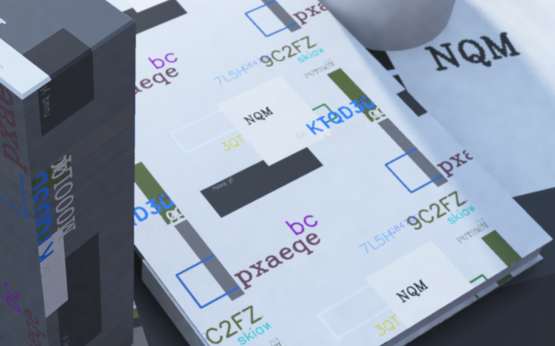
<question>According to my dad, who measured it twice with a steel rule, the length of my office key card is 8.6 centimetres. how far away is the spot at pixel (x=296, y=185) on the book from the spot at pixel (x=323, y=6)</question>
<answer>10.9 centimetres</answer>
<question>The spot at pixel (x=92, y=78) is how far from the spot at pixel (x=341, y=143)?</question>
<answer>20.4 centimetres</answer>
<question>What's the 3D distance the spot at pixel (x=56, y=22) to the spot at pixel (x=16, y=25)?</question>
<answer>1 centimetre</answer>
